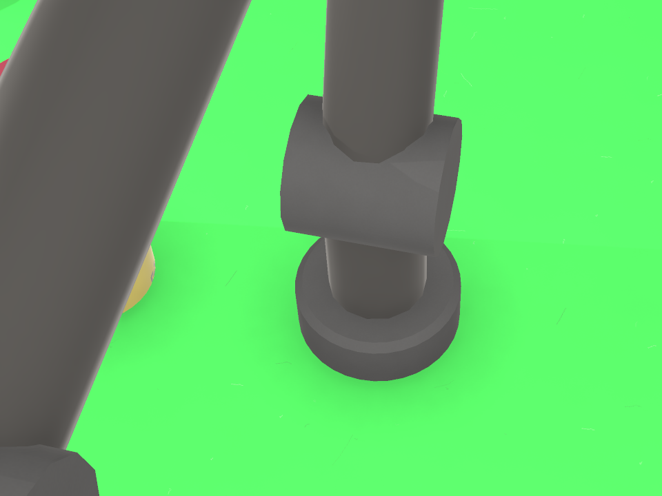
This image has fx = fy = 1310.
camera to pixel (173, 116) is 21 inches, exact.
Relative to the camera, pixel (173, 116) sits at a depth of 21 inches.
